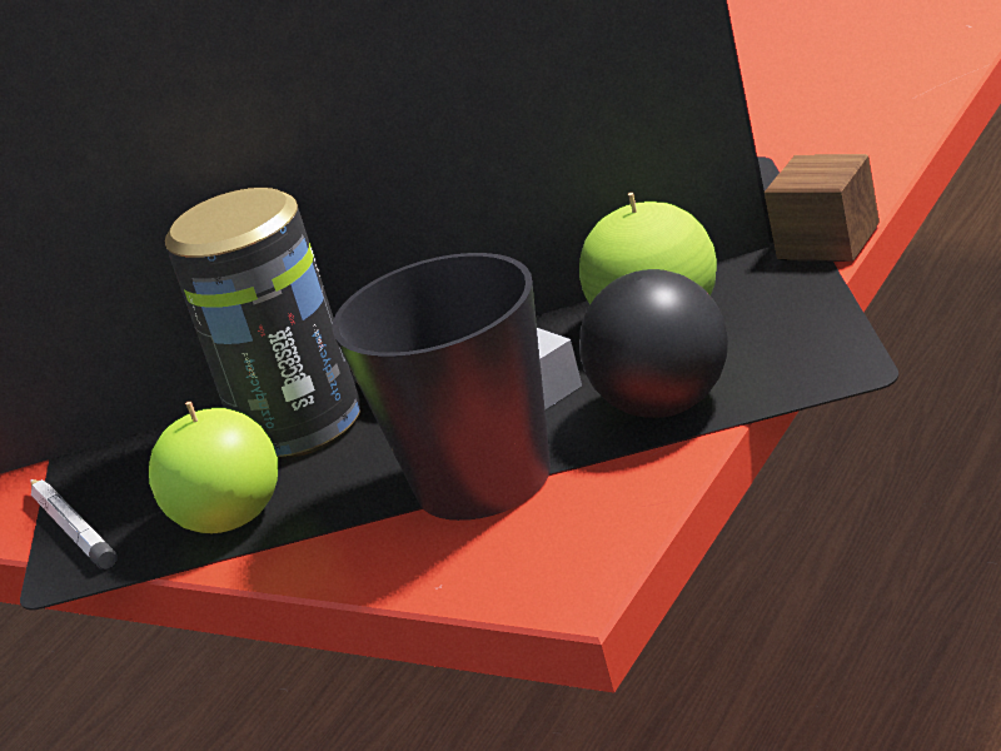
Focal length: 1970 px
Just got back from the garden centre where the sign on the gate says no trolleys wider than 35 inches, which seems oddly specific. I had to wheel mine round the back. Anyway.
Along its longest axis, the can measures 5.2 inches.
